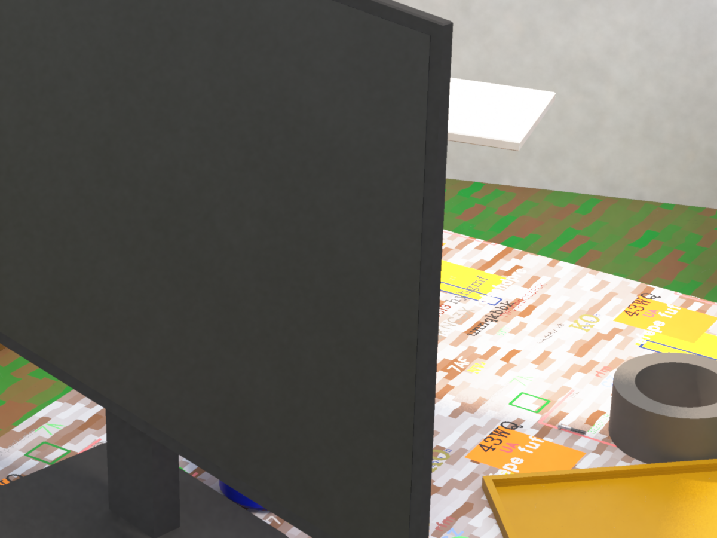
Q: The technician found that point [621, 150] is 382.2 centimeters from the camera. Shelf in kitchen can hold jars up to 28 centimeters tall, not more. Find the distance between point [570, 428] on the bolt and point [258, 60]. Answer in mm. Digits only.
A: 521
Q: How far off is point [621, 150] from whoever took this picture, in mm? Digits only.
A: 3822
